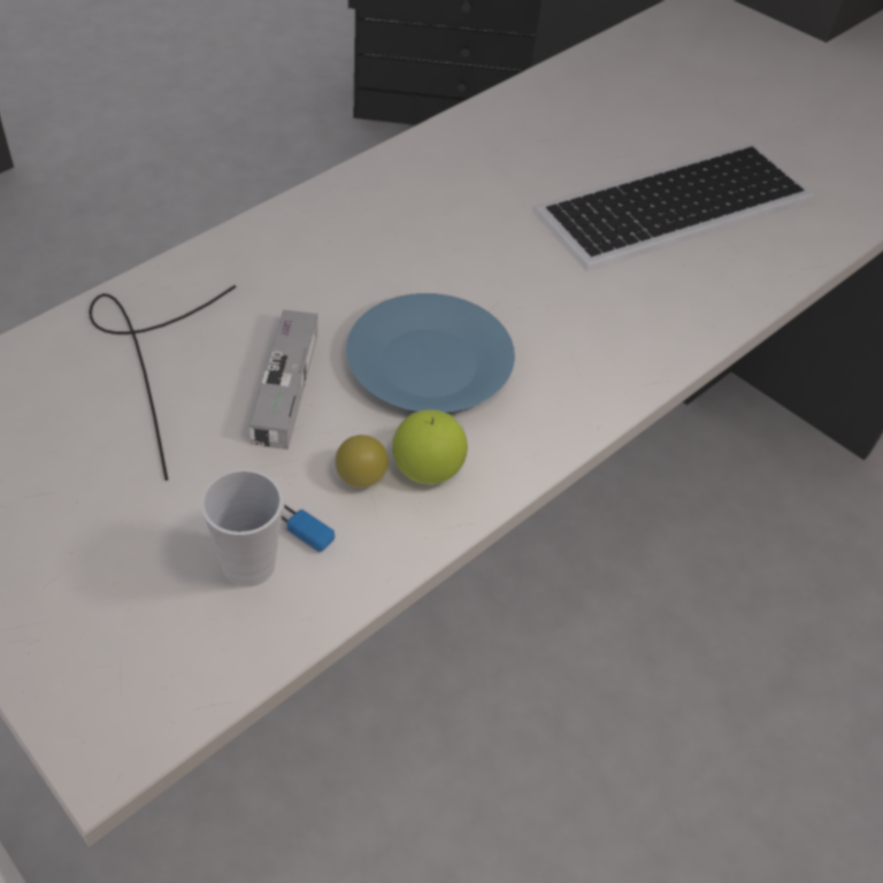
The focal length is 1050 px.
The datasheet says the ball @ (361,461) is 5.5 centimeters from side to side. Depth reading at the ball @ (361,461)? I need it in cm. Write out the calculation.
Actual size ≈ 5.5 cm, as given
Endpoints: (342, 442), (380, 479)
Size in pixels = √((380 − 342)² + (479 − 442)²) = 53 px
Distance = focal length × actual size / size in pixels = 1050 × 5.5 / 53 = 109.0 cm
